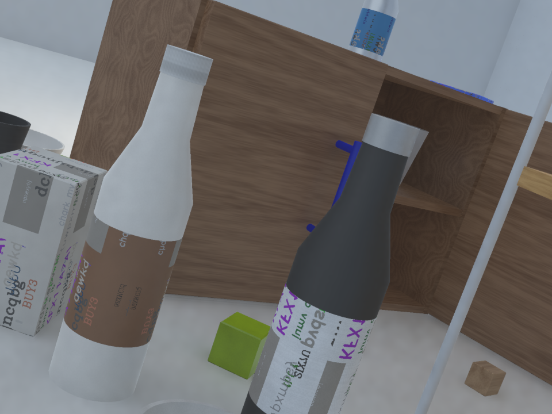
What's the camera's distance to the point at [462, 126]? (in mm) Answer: 932 mm.
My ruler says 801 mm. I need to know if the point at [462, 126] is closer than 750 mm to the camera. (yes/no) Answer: No.
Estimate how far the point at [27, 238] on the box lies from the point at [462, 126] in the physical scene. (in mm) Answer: 514 mm.
